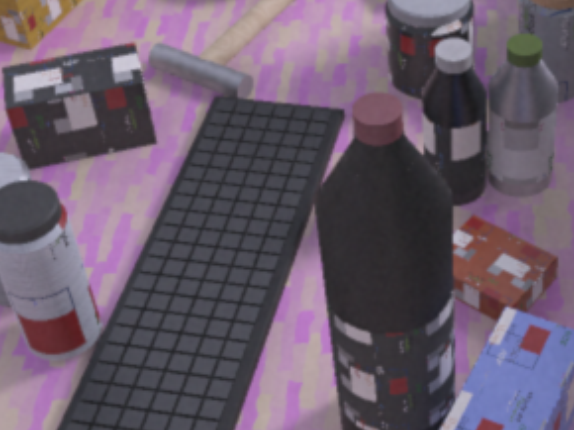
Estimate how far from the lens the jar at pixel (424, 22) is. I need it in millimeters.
around 1145 millimetres

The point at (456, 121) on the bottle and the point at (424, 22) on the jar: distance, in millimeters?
around 147 millimetres

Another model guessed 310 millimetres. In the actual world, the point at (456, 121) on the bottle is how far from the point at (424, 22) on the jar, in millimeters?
around 147 millimetres

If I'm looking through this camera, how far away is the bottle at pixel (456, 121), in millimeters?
around 1038 millimetres

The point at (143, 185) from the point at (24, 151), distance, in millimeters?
around 114 millimetres

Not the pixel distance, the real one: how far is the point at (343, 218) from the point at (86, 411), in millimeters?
around 314 millimetres

